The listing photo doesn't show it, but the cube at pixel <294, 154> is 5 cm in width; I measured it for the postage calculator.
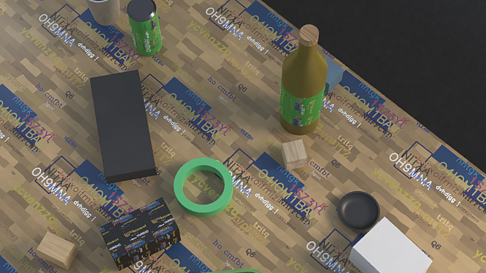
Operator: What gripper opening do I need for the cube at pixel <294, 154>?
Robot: 5 cm
